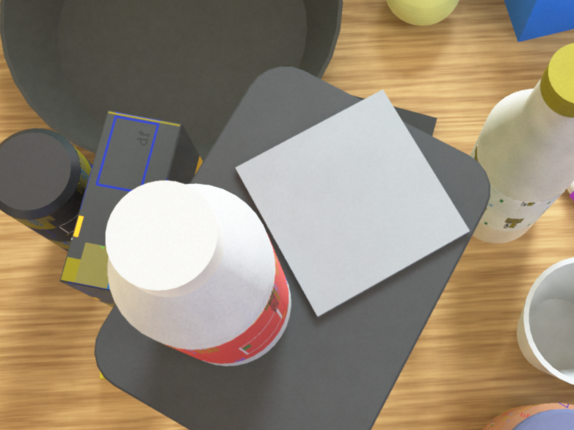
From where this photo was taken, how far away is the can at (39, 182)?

about 19 inches

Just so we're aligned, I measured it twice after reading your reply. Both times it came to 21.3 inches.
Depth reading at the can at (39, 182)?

21.3 inches

